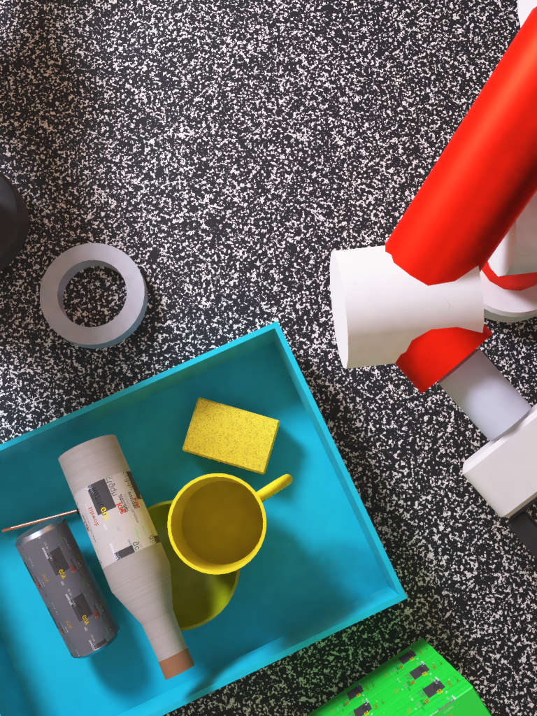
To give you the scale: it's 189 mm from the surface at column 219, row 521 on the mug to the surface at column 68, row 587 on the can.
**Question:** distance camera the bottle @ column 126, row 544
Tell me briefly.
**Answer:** The camera is 855 mm from the bottle @ column 126, row 544.

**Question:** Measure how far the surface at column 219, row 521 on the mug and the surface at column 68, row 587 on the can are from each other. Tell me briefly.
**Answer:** 189 mm, going by the figure you gave.

